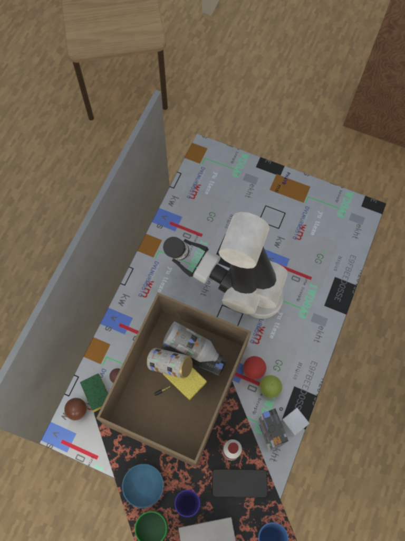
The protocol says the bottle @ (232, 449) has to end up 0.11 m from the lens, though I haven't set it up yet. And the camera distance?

1.7 m

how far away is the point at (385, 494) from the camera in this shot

2.44 m

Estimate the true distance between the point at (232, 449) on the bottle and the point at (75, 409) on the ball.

0.47 m

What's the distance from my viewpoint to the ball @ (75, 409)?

1.78 m

